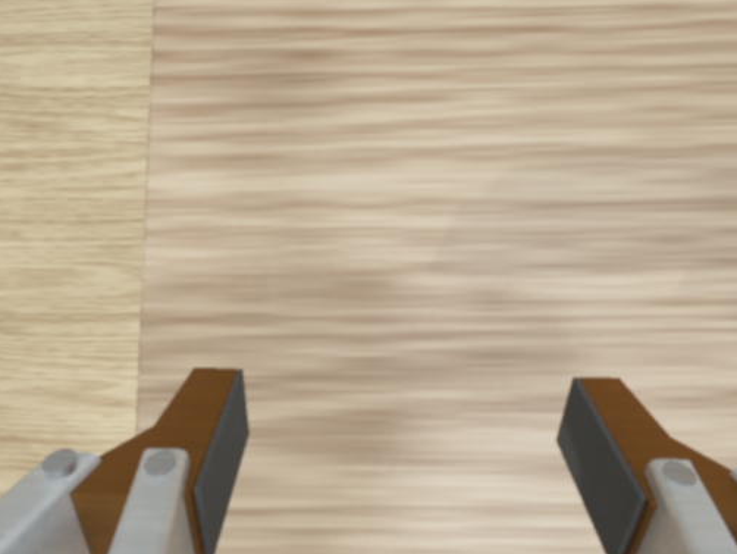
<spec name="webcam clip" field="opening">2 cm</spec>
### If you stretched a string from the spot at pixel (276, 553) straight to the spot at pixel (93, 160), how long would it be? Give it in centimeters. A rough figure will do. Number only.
84

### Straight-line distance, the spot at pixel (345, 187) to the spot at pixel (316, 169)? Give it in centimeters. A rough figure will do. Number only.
1

